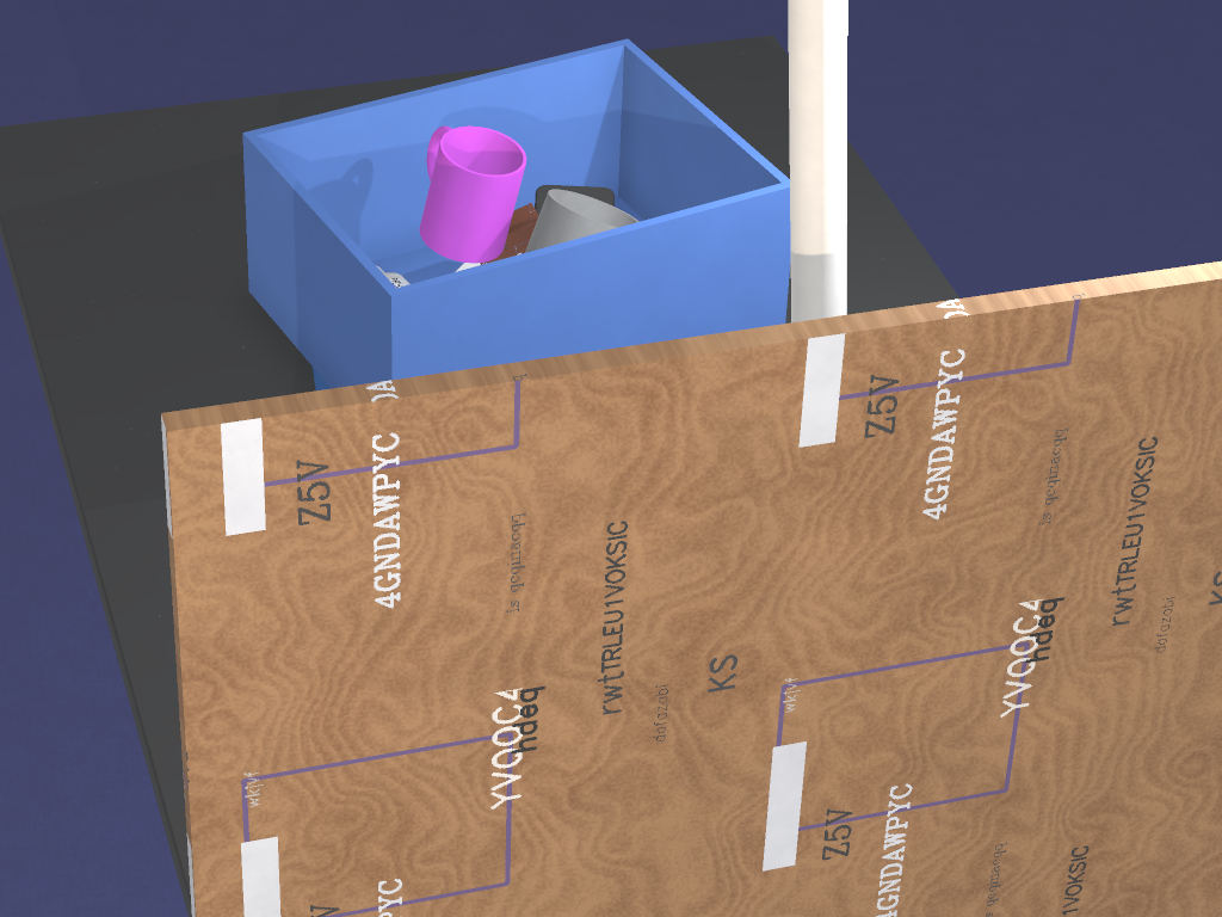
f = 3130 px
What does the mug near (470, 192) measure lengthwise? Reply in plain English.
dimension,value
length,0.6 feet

0.6 feet end to end.

